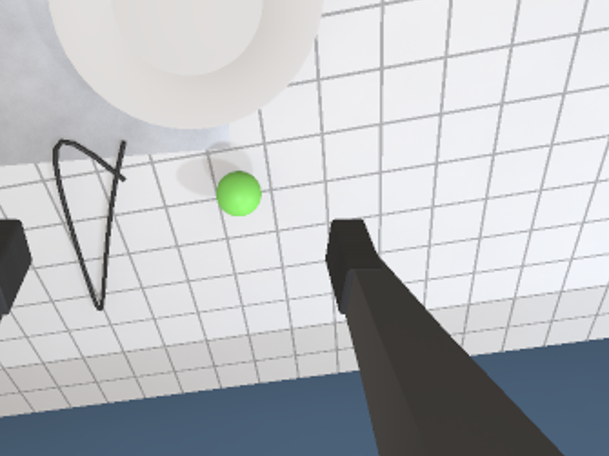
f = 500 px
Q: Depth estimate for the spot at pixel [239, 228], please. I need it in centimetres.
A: 48 centimetres
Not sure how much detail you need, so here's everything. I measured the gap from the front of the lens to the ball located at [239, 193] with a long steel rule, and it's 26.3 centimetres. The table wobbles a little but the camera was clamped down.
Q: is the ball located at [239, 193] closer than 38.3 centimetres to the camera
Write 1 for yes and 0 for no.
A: 1
